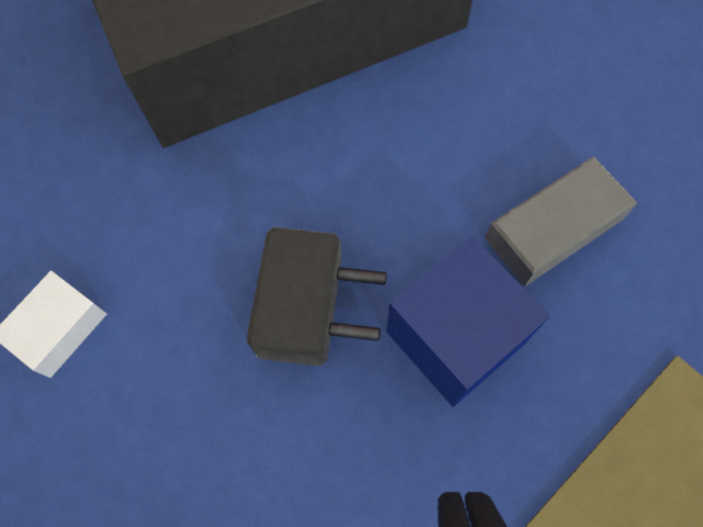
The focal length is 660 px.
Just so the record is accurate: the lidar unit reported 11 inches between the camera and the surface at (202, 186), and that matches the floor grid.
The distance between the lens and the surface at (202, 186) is 11 inches.
